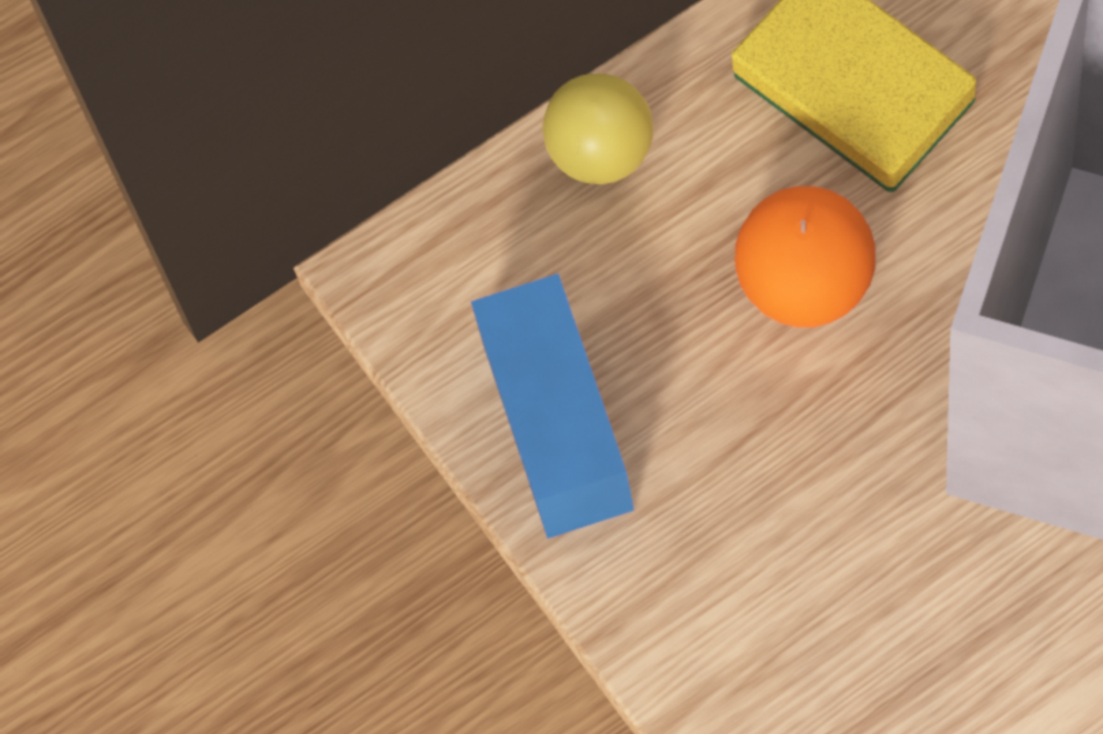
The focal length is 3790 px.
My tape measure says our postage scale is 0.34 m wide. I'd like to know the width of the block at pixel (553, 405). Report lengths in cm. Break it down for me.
Distance ≈ 186.1 cm
Edge pixels: (507, 420), (598, 390)
Span in pixels = √((598 - 507)² + (420 - 390)²) = 96 px
Physical span = distance × span in pixels / focal length = 186.1 × 96 / 3790 = 4.7 cm
